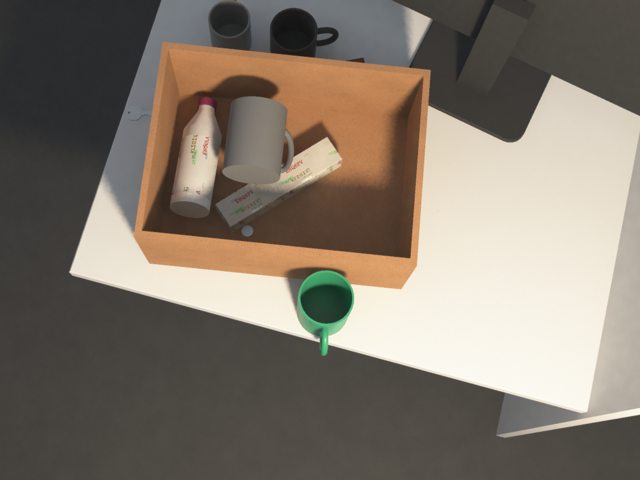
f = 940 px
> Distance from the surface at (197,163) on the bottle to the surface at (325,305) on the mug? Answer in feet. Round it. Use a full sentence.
The Euclidean distance from the surface at (325,305) on the mug to the surface at (197,163) on the bottle measures 1 ft.
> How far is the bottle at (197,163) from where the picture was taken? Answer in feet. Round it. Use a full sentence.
Along the camera's viewing axis, the bottle at (197,163) is 5 ft out.
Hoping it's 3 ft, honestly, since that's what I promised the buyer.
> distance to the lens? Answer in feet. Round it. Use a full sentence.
The bottle at (197,163) sits 5 ft from the camera.
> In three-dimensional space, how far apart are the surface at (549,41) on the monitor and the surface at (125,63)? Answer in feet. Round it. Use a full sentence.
Taking depth into account, the surface at (549,41) on the monitor and the surface at (125,63) are 4 ft apart.
